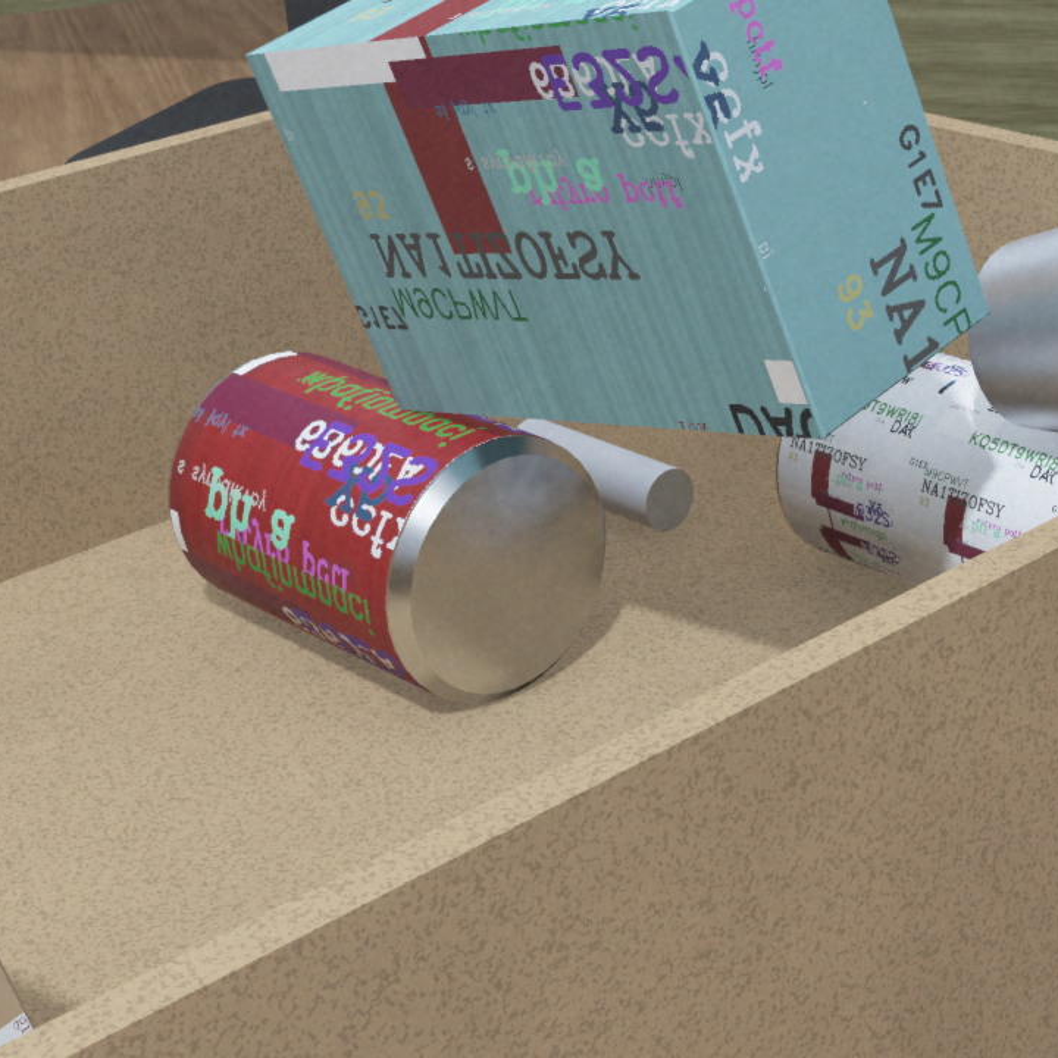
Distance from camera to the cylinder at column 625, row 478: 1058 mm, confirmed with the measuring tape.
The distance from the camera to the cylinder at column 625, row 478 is 1058 mm.
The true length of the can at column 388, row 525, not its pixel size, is 168 mm.
